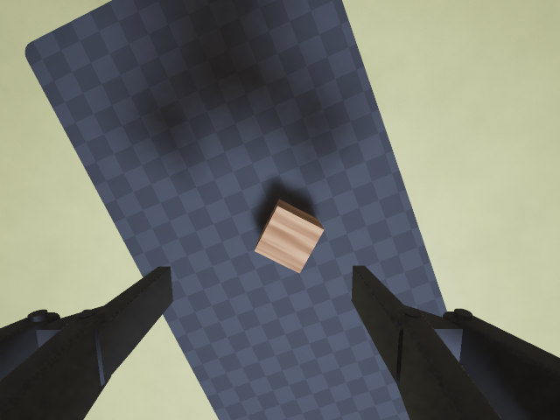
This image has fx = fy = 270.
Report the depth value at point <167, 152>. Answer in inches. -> about 8.6 in
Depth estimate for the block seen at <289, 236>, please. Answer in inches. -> about 7.5 in
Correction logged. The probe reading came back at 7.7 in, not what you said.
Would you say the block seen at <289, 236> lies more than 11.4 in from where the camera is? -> no
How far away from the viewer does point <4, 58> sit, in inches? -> about 8.5 in
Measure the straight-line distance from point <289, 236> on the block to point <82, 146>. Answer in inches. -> about 7.5 in
